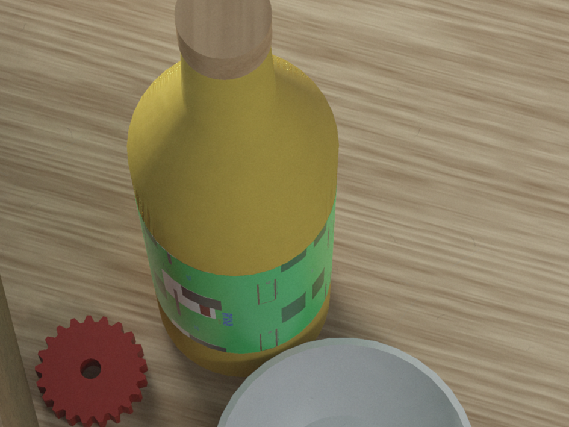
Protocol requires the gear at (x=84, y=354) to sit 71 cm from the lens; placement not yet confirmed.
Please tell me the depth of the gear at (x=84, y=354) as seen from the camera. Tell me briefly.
Maybe 92.1 cm.

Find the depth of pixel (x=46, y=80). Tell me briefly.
The depth is 97.5 cm.

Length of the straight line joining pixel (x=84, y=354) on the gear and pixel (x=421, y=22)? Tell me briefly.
Approximately 22 cm.

